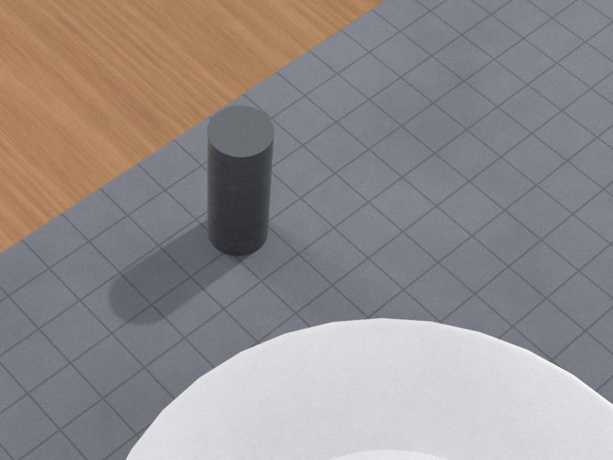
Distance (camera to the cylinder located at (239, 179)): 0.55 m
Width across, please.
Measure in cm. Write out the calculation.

Distance from the camera ≈ 55.0 cm (given)
Edges: (207, 180), (271, 180)
Size in the image = 271 − 207 = 64 px
Focal length ≈ 1340 px
Physical size = distance from the camera × size in the image / focal length = 55.0 × 64 / 1340 = 2.6 cm
